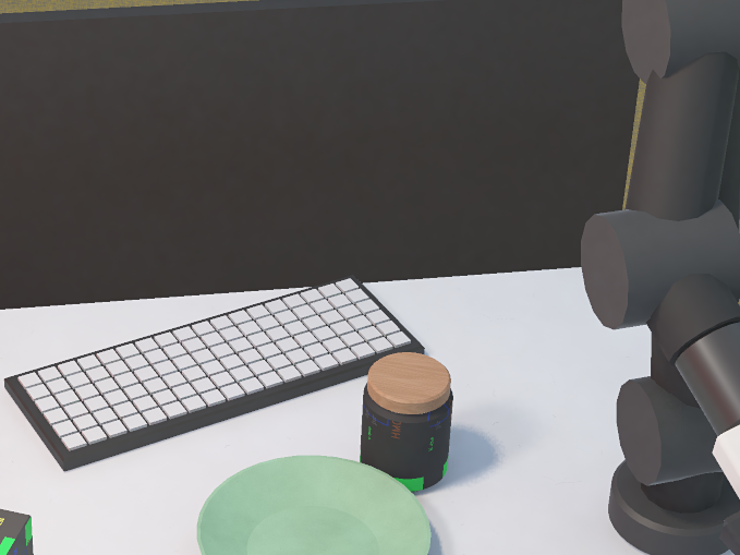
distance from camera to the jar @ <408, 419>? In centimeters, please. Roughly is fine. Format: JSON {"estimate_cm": 180}
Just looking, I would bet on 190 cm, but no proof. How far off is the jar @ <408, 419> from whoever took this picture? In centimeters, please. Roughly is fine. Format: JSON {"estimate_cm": 180}
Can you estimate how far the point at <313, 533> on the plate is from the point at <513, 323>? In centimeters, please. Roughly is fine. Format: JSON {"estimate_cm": 36}
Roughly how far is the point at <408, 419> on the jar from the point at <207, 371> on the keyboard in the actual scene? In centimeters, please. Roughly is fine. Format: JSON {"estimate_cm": 23}
